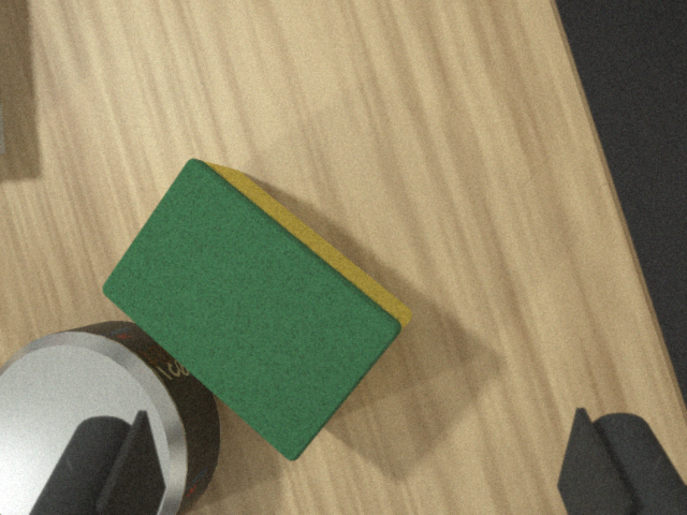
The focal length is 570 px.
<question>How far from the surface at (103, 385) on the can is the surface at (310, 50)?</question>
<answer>roughly 140 mm</answer>
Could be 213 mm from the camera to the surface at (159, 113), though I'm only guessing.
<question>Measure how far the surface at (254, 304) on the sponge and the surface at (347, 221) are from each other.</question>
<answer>roughly 50 mm</answer>
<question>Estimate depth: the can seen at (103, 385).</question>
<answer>roughly 194 mm</answer>
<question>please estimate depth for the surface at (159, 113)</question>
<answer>roughly 224 mm</answer>
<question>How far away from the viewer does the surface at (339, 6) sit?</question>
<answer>roughly 206 mm</answer>
